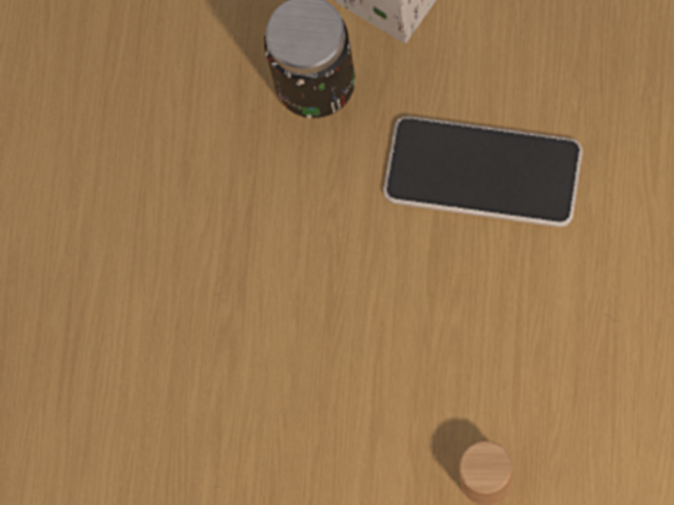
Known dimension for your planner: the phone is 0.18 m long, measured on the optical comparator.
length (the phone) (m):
0.18
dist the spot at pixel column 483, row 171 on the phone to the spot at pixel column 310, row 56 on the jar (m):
0.21
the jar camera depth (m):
2.49
